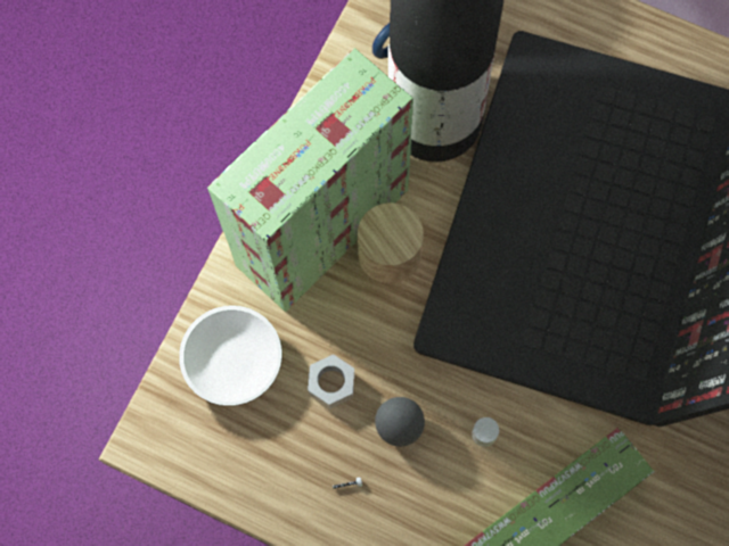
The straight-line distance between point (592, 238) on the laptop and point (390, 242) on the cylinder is 18.9 cm.
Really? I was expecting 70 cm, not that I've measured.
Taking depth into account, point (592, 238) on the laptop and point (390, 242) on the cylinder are 18.9 cm apart.
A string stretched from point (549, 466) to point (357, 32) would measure 45 cm.
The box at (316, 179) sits 99.7 cm from the camera.
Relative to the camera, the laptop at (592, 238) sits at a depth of 118.1 cm.
